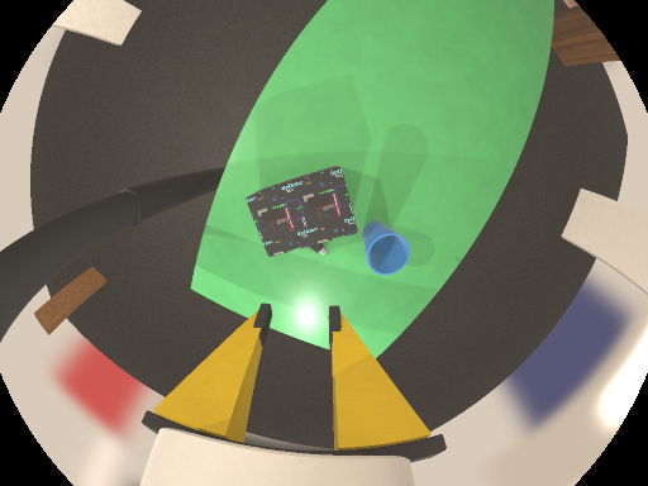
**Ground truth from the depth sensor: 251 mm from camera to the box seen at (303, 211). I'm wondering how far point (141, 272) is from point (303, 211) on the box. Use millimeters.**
1807 mm

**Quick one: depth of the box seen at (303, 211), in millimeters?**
251 mm

